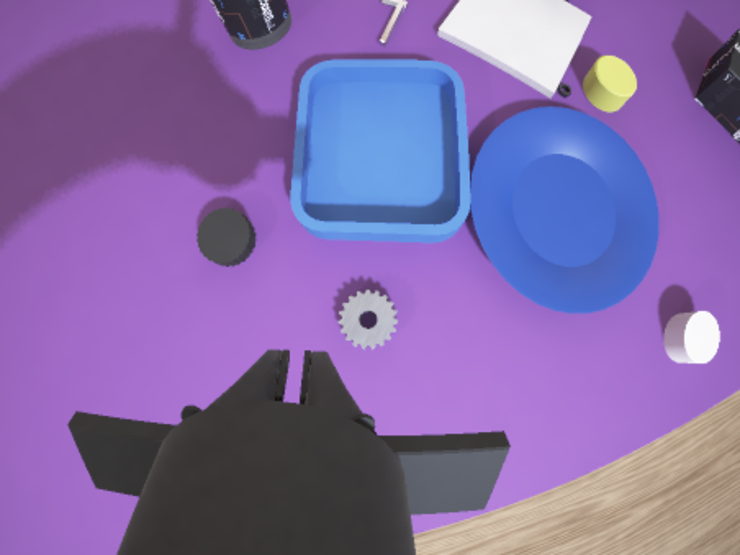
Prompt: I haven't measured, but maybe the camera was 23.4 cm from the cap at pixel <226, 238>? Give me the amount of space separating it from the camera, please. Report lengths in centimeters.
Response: 28.2

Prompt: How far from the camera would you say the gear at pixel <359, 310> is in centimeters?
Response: 27.6

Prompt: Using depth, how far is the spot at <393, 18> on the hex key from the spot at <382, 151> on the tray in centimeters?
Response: 11.8

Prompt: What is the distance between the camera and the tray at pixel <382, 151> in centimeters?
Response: 29.9

